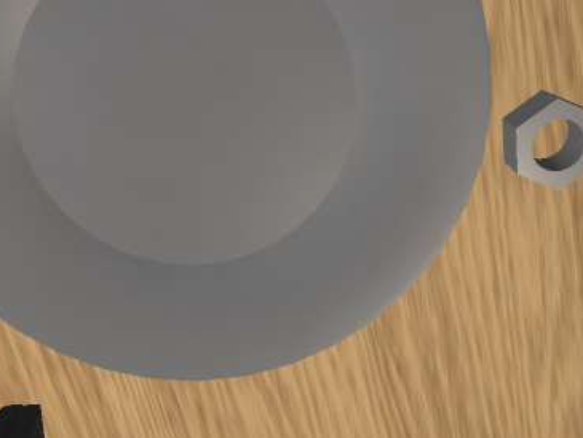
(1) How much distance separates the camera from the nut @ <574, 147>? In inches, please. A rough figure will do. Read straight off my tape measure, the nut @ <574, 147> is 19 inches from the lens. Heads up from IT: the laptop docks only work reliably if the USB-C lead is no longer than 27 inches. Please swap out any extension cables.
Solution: 19 inches, as you mentioned.
